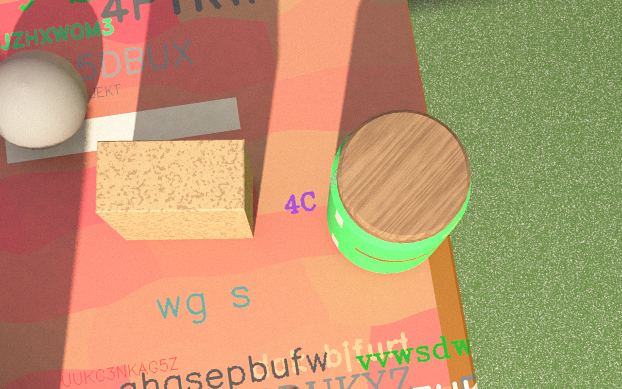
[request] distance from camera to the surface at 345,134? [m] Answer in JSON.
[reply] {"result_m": 0.63}
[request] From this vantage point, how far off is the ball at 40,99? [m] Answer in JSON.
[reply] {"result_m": 0.577}
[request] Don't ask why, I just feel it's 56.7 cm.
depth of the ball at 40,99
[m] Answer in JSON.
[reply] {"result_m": 0.577}
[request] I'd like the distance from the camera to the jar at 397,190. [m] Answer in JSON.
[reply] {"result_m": 0.503}
